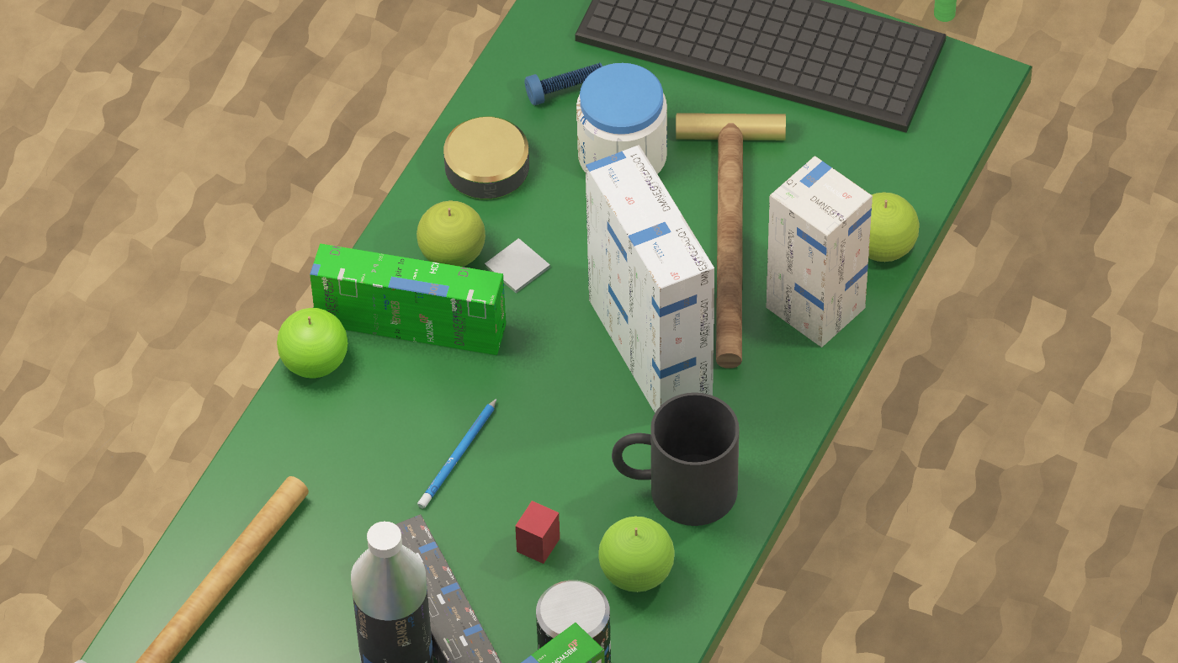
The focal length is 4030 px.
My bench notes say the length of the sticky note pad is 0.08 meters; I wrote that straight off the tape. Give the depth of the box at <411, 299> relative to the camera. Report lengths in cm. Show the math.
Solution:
True size ≈ 19.0 cm
Opposite edges: (311, 283), (505, 315)
Apparent size = √((505 - 311)² + (315 - 283)²) = 197 px
Depth = focal length × true size / apparent size = 4030 × 19.0 / 197 = 388.7 cm
